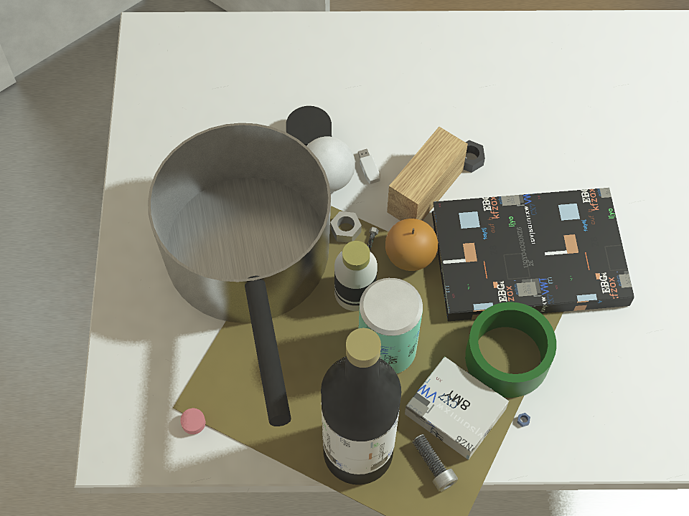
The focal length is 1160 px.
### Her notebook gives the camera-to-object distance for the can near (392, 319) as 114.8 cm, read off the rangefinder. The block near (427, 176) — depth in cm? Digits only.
129.1

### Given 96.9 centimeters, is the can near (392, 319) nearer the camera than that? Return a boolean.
false

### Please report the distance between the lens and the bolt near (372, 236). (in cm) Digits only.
131.5

